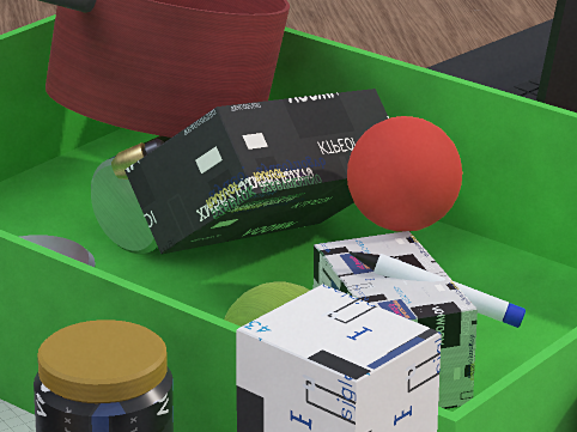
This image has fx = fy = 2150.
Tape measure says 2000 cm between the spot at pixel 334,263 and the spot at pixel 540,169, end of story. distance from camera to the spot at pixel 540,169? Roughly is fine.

~155 cm.

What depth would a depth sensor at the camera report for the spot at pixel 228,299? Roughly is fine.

~152 cm.

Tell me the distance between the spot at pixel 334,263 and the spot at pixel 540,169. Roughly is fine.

2000 cm can't be right. It looks like about 22 cm.

